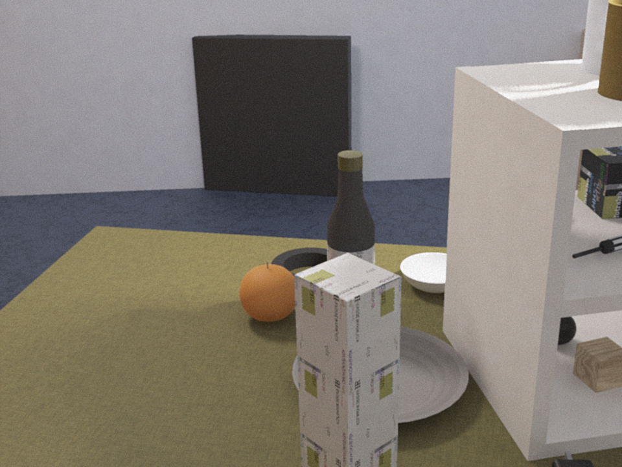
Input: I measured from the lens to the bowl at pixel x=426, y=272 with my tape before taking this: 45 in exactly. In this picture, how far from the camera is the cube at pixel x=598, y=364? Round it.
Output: about 33 in
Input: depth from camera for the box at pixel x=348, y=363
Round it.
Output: about 26 in
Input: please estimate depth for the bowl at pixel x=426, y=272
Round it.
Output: 45 in
